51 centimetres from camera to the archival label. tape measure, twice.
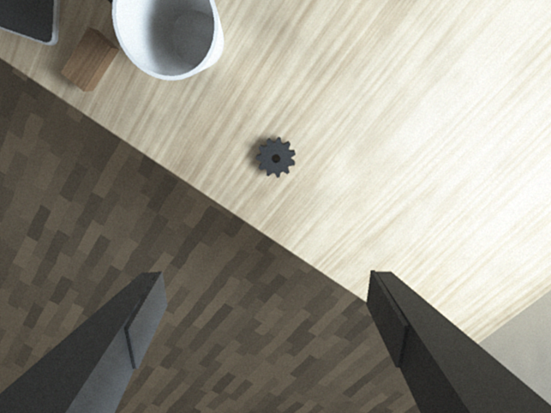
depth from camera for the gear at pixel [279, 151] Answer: About 36.5 centimetres.
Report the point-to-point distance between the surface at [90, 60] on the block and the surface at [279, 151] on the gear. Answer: My estimate is 22.1 centimetres.
